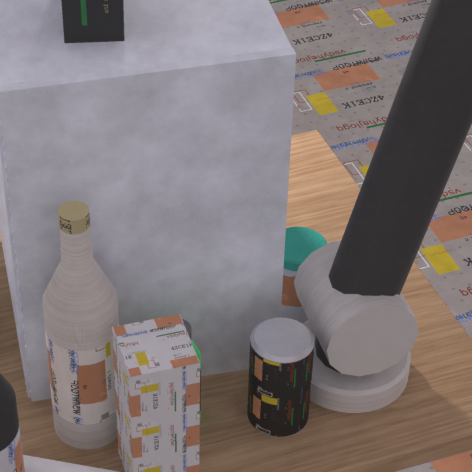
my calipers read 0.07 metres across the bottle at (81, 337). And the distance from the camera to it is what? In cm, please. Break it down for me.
Actual span ~ 7.0 cm (from the question)
Endpoints: (44, 326), (119, 323)
Apparent span = sqrt((119 - 44)**2 + (326 - 323)**2) = 75 px
Focal length ~ 1370 px
Depth = focal length * actual span / apparent span = 1370 * 7.0 / 75 = 127.9 cm
